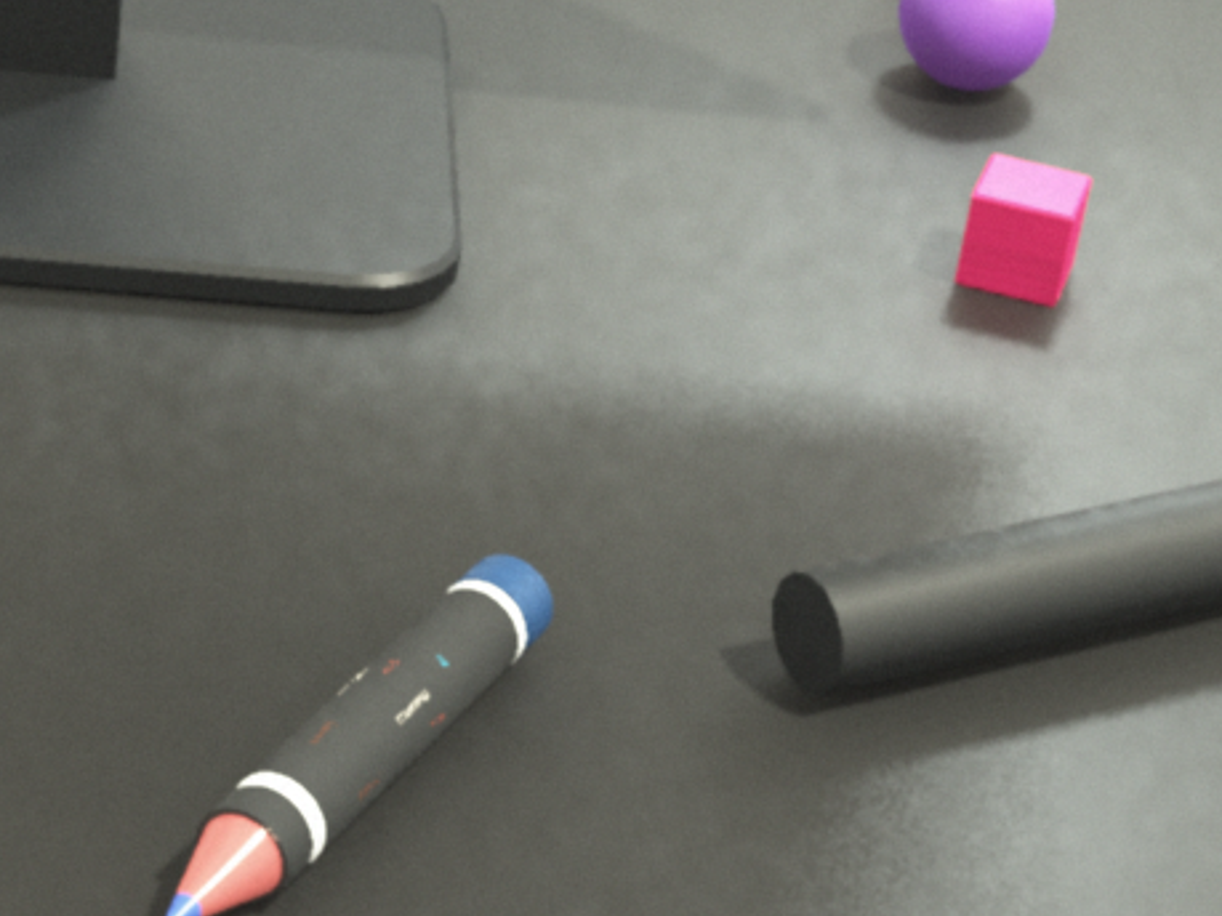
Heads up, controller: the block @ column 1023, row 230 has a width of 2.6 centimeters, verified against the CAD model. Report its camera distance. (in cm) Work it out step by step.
Actual span ≈ 2.6 cm (as stated)
Opposite edges: (967, 217), (1075, 243)
Span in pixels = sqrt((1075 - 967)^2 + (243 - 217)^2) = 111 px
Focal length ≈ 3990 px
Depth = focal length * actual span / span in pixels = 3990 * 2.6 / 111 = 93.5 cm
